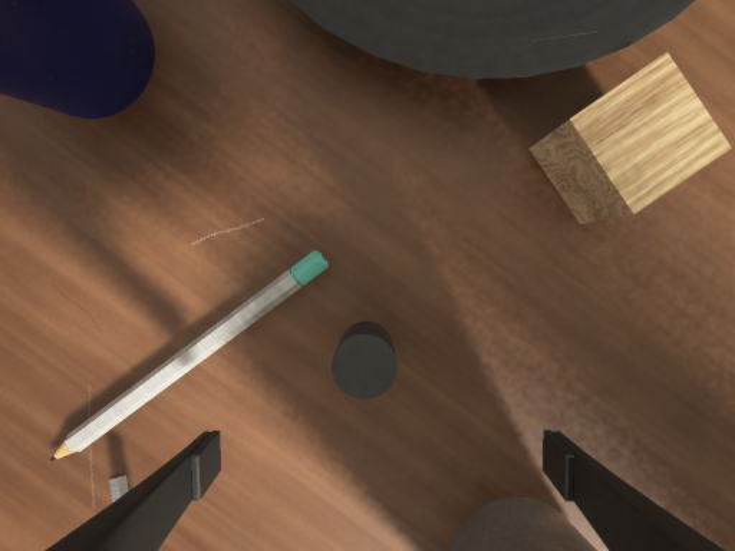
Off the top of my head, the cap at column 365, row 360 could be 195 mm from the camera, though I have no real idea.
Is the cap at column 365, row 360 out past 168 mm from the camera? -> no
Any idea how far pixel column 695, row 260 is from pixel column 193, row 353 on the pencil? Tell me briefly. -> approx 186 mm
